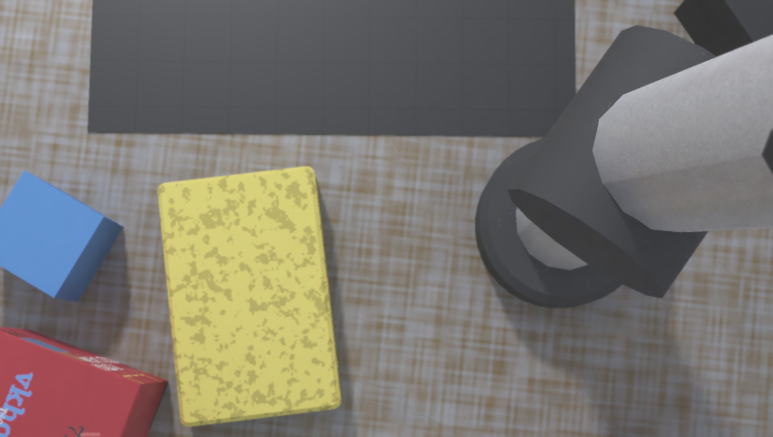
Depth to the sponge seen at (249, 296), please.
55.7 cm

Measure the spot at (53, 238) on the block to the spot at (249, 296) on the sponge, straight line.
9.3 cm

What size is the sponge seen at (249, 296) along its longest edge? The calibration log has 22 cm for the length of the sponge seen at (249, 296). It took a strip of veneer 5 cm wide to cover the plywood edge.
22 cm

